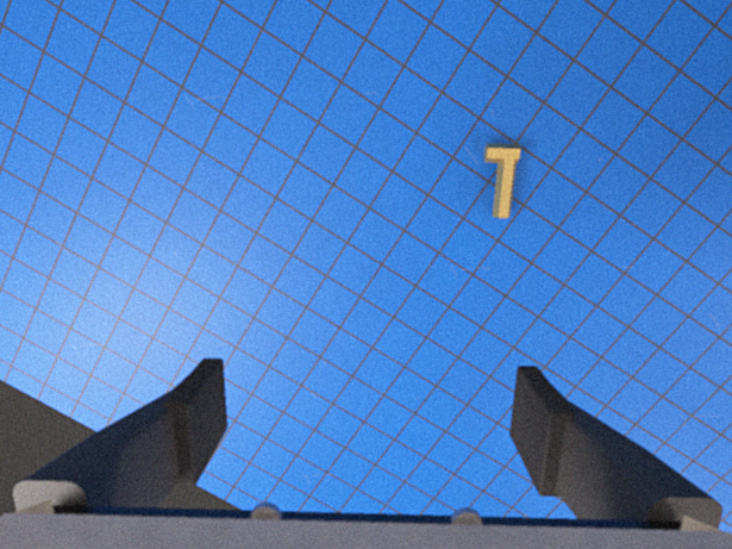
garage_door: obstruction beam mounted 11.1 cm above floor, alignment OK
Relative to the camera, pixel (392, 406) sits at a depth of 27 cm.
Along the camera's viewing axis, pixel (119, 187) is 24.4 cm out.
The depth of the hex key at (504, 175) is 22.2 cm.
